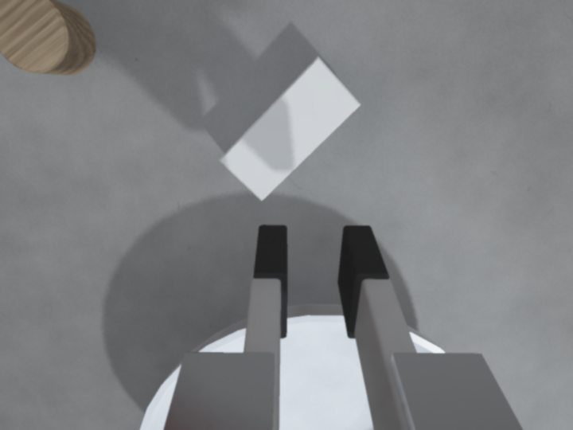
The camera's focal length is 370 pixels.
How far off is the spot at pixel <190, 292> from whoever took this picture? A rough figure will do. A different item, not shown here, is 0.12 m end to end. 0.2 m
